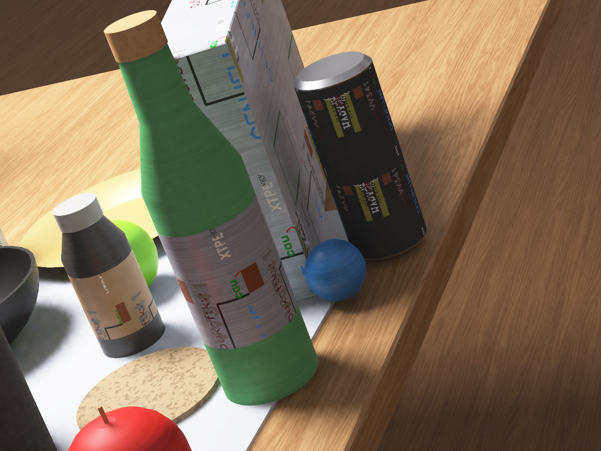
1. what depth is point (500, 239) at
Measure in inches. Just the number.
90
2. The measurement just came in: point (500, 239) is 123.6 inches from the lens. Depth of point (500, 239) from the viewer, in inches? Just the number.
123.6
